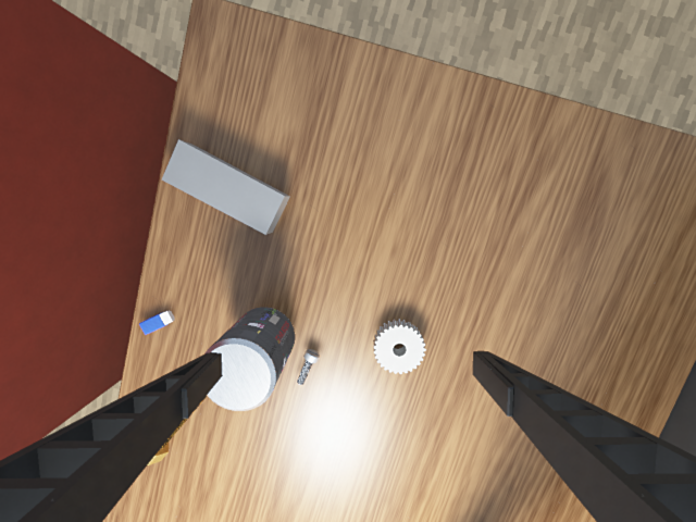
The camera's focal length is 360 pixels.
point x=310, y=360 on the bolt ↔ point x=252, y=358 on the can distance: 0.109 m
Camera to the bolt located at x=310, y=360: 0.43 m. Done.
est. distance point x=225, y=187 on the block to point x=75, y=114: 0.542 m
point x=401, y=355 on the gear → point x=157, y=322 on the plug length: 0.297 m
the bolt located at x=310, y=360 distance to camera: 0.43 m
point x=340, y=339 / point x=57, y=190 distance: 0.66 m
